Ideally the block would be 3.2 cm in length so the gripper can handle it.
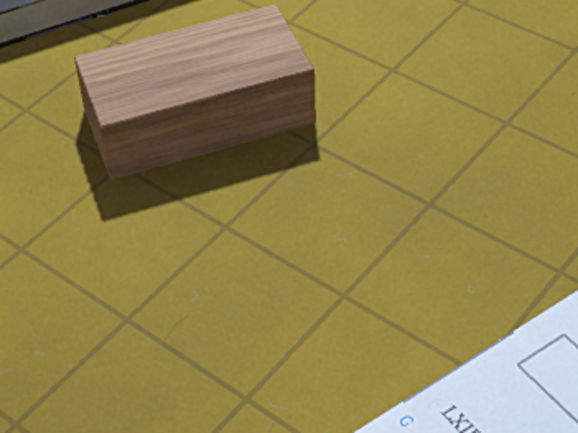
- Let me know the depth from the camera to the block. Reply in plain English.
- In camera coordinates, the block has a depth of 35.5 cm.
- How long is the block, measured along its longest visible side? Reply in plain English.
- The overall length of the block works out to 6.3 cm.
